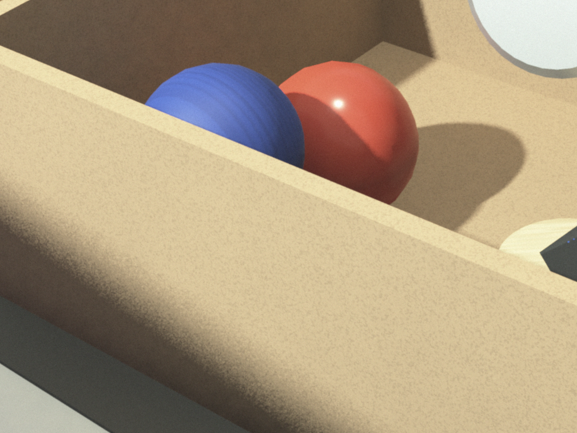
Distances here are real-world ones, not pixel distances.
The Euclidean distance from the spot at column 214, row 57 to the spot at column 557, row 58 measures 18.6 cm.
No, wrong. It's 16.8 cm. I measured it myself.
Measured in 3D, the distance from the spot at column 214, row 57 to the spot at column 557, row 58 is 16.8 cm.
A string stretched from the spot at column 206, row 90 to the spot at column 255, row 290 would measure 8.6 cm.
